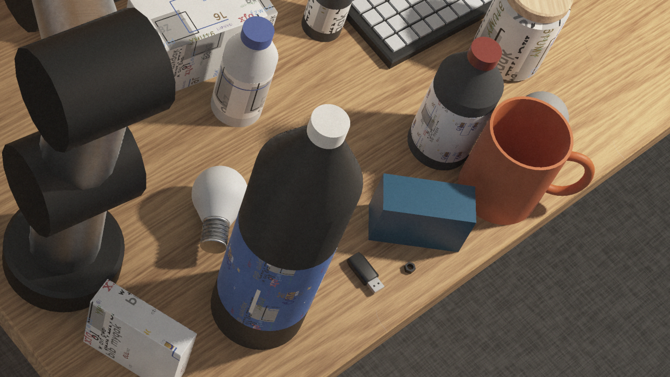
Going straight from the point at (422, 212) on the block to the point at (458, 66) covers 14.3 cm.
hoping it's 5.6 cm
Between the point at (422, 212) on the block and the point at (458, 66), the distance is 14.3 cm.
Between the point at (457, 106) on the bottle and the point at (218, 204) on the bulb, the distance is 24.6 cm.
